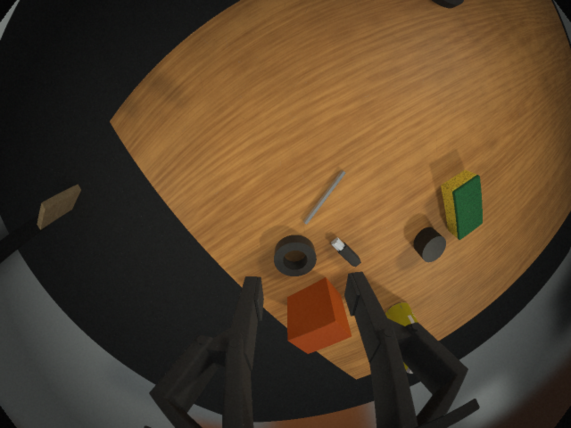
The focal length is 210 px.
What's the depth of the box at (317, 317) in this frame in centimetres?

25.4 cm.

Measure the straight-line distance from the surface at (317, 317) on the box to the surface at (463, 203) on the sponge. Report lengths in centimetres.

25.5 cm.

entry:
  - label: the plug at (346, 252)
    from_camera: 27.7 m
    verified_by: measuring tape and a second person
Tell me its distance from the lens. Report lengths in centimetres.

Roughly 27.7 cm. The 27.7 m figure must have the wrong number or unit.

